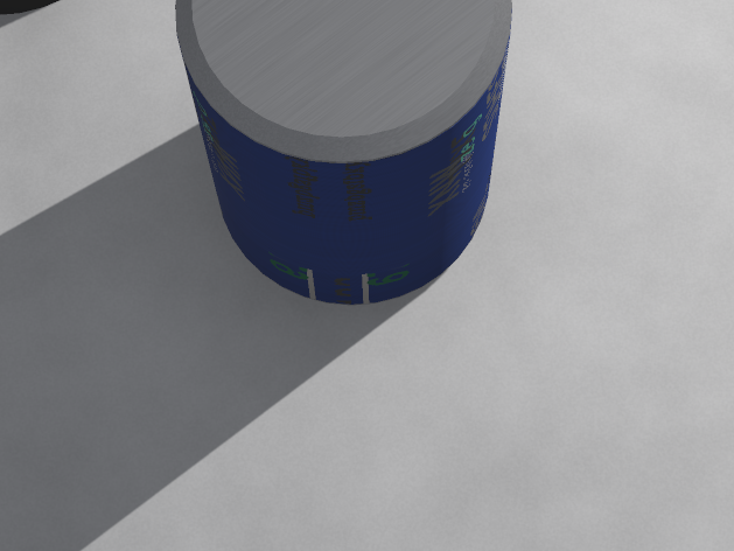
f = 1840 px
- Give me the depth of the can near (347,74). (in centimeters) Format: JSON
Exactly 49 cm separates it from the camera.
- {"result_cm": 49}
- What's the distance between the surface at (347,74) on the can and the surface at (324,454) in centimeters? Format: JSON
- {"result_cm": 15.6}
